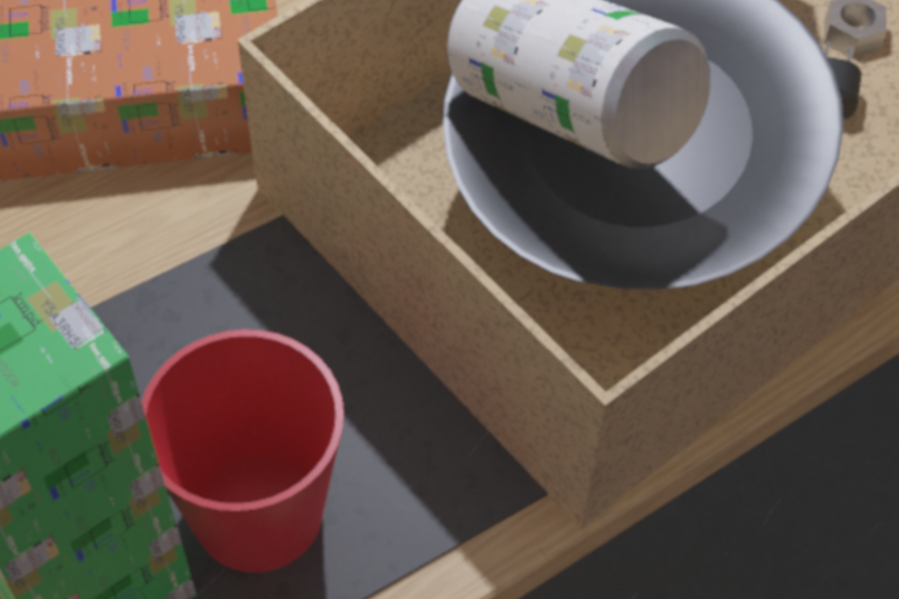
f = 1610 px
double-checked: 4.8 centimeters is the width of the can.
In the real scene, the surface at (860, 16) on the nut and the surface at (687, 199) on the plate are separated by 16.4 centimeters, point to point.
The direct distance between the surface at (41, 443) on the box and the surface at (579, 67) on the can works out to 22 centimeters.
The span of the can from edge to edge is 4.8 centimeters.
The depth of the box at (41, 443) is 42.1 centimeters.
